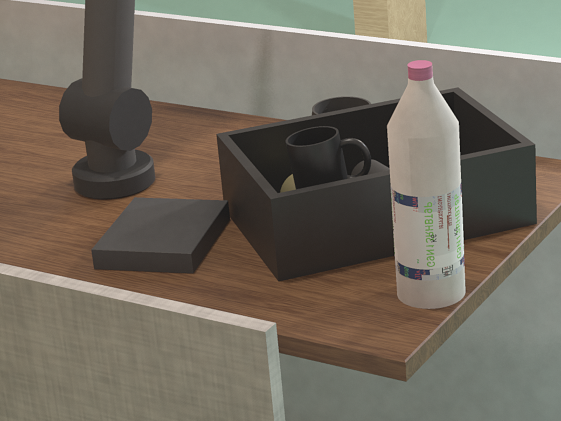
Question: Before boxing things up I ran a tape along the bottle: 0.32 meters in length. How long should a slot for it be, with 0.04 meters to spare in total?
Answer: 0.36 meters.

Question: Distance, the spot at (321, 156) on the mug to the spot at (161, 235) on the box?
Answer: 0.26 meters.

